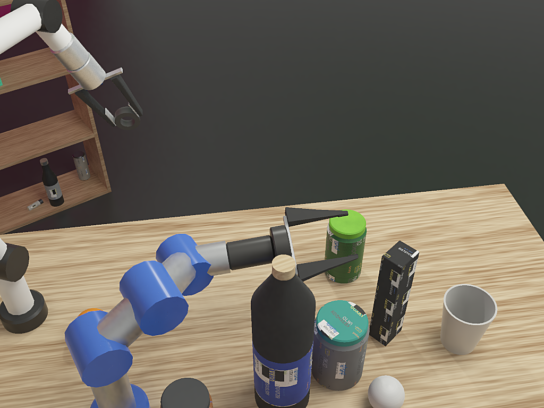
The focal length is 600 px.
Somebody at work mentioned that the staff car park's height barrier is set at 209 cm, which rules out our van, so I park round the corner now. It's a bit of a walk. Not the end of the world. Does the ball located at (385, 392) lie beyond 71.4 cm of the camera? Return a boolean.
true
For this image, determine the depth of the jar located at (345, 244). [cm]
around 105.5 cm
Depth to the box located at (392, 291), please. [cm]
around 93.5 cm
